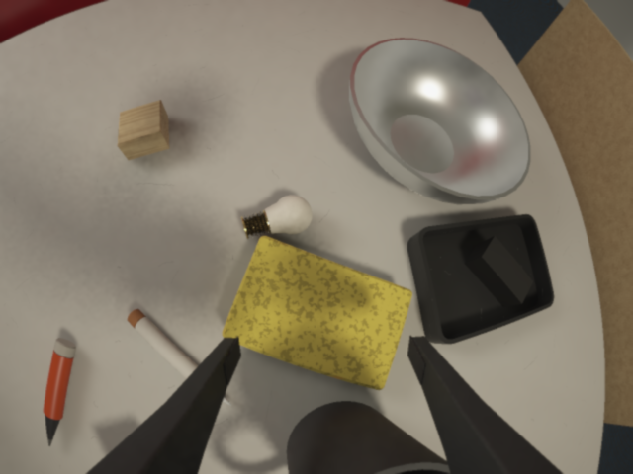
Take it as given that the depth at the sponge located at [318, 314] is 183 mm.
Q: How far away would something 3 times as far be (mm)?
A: 549 mm
